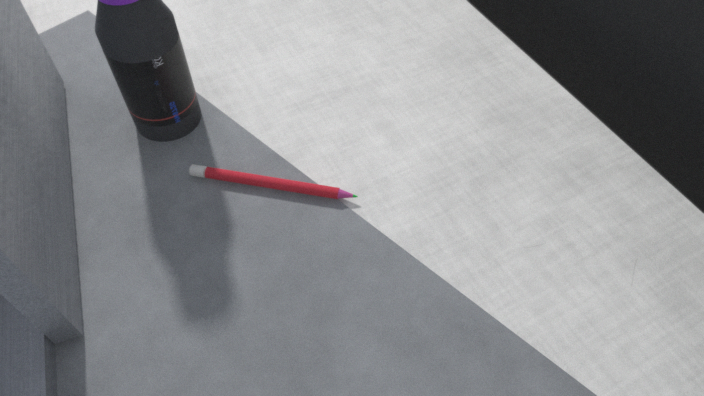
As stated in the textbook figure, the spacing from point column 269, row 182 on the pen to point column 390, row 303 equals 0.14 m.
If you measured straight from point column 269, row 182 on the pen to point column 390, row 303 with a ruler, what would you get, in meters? 0.14 m
